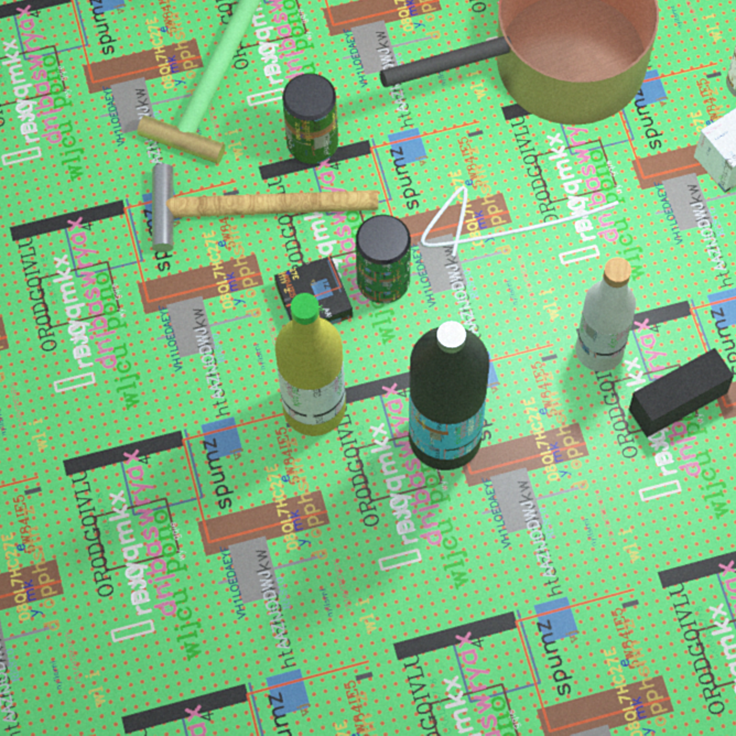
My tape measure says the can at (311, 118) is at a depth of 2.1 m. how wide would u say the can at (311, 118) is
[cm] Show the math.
Distance from the camera = 210.0 cm, as given
Endpoints: (284, 121), (336, 115)
Apparent size = sqrt((336 - 284)^2 + (121 - 115)^2) = 52 px
Focal length: about 2170 px
Actual size = distance from the camera * apparent size / focal length = 210.0 * 52 / 2170 = 5.0 cm
